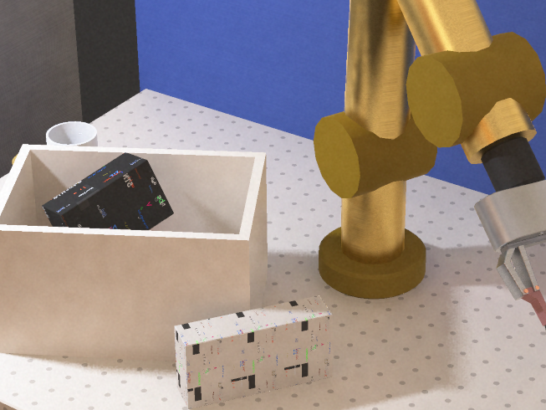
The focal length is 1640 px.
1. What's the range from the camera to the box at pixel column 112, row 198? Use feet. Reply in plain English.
Along the camera's viewing axis, the box at pixel column 112, row 198 is 6 feet out.
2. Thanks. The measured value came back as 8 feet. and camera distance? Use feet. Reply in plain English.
The box at pixel column 112, row 198 sits 8 feet from the camera.
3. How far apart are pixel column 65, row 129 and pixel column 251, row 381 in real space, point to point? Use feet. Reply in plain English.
The direct distance between pixel column 65, row 129 and pixel column 251, row 381 works out to 2 feet.
